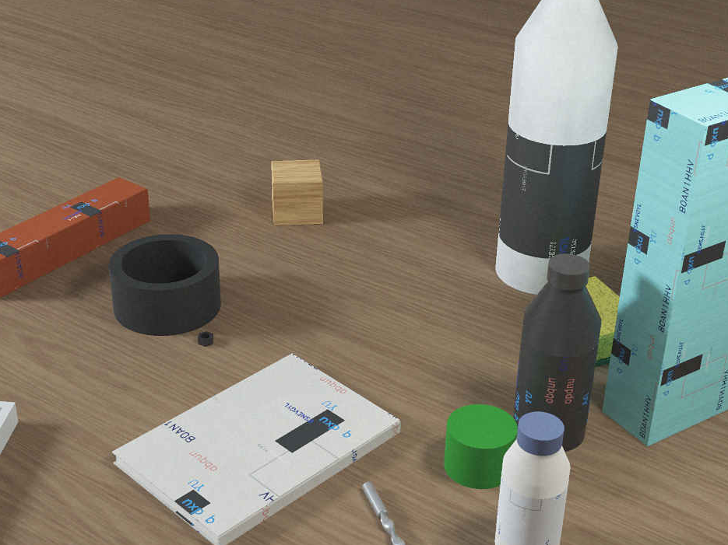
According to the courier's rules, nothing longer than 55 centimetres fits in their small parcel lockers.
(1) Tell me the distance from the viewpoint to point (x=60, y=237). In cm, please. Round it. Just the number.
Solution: 113
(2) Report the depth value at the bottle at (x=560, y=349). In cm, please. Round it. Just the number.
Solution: 87
